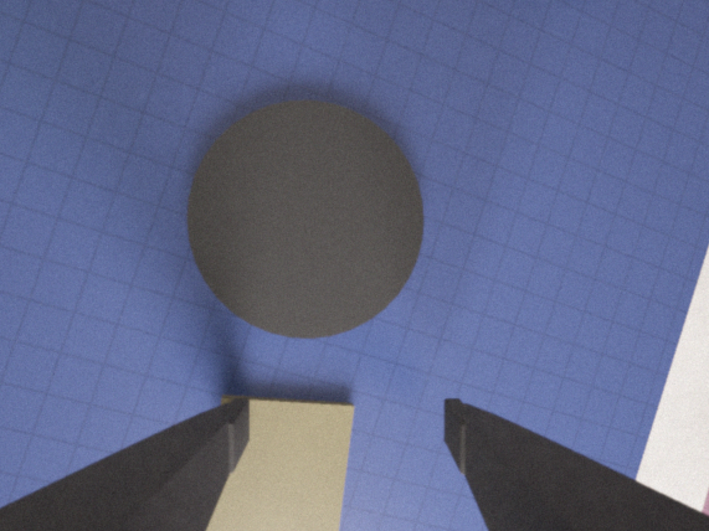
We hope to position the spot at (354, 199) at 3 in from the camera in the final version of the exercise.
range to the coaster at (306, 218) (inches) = 7
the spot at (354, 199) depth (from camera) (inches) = 7
